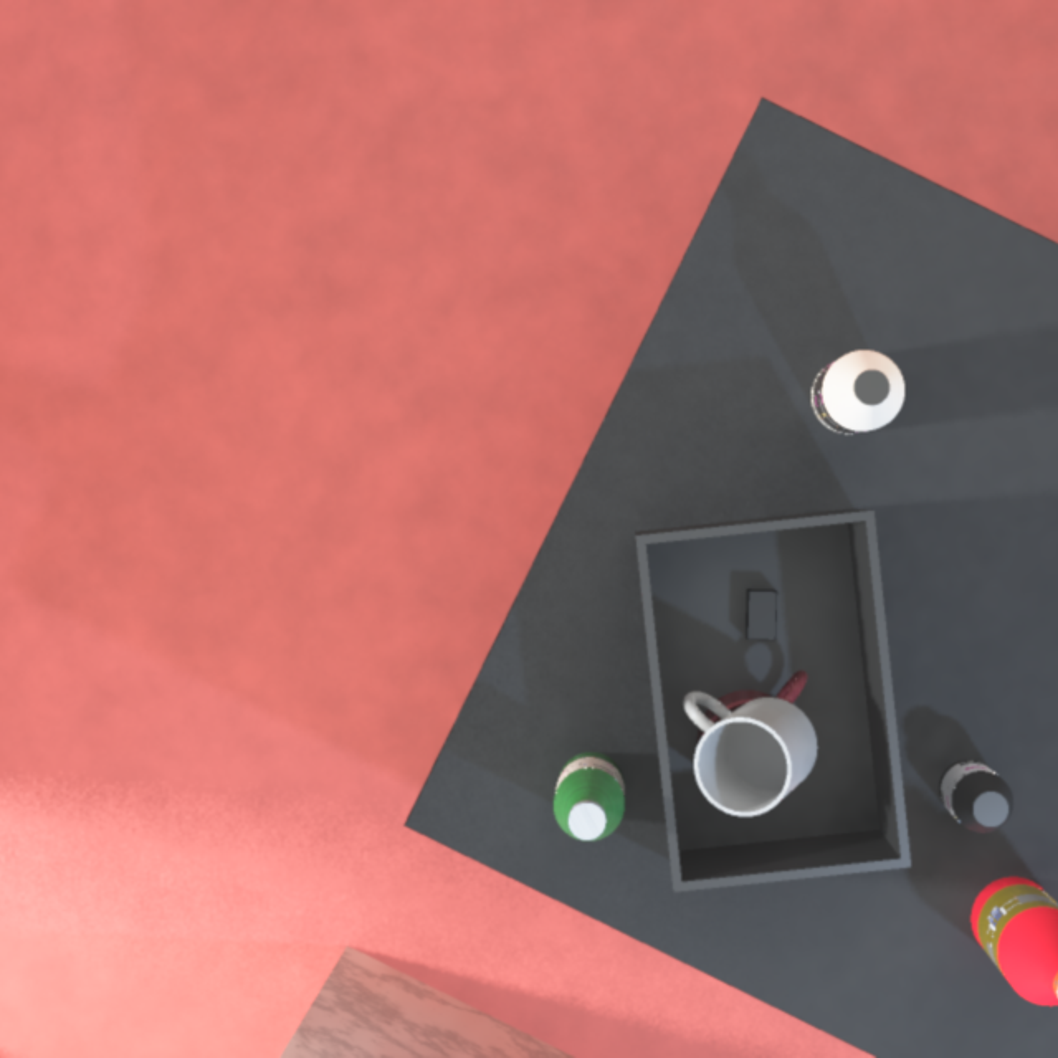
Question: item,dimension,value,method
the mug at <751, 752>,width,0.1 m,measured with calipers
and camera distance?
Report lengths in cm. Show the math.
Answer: Actual size ≈ 10.0 cm (given)
Edges: (696, 753), (815, 753)
Size in pixels = 815 − 696 = 119 px
Focal length ≈ 2360 px
Distance = focal length × actual size / size in pixels = 2360 × 10.0 / 119 = 198.3 cm
